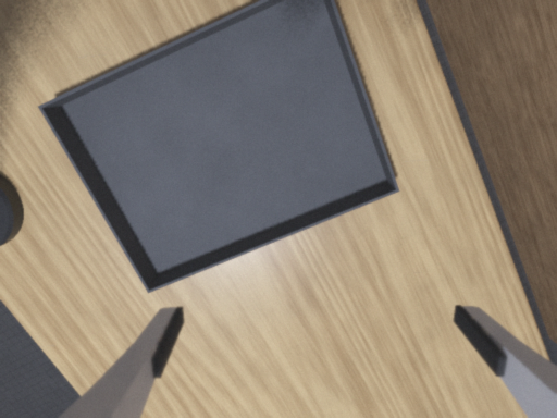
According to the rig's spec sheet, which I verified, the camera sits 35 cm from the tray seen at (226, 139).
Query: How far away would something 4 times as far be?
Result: 140 cm
